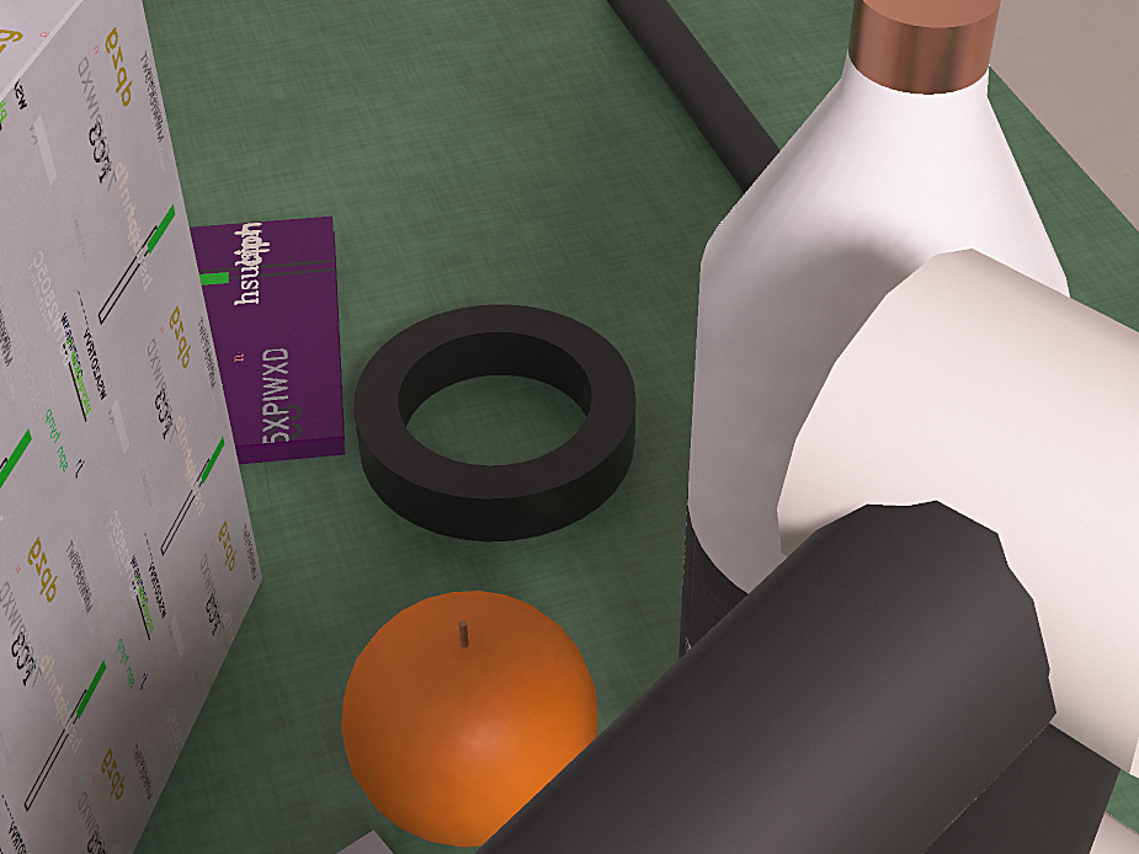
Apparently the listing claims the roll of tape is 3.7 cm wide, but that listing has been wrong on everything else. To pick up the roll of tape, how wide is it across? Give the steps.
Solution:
Distance ≈ 68.3 cm
Edges: (356, 422), (634, 422)
Span in pixels = 634 − 356 = 278 px
Focal length ≈ 1770 px
Actual span = distance × span in pixels / focal length = 68.3 × 278 / 1770 = 10.7 cm
